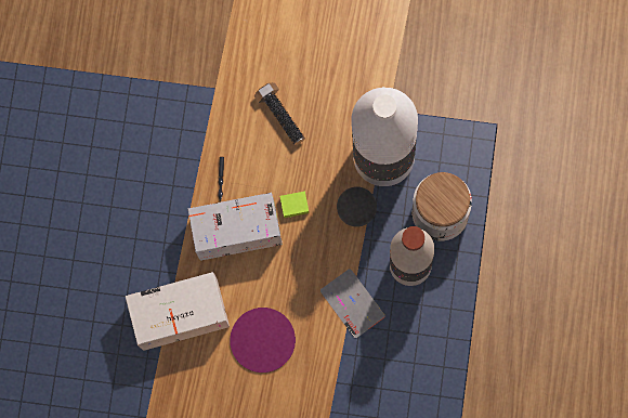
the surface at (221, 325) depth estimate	2.81 m
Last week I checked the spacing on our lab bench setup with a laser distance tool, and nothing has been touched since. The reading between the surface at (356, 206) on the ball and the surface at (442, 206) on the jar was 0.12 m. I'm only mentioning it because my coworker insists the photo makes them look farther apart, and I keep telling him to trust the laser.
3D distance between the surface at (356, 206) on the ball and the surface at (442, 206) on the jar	0.12 m
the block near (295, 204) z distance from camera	2.61 m
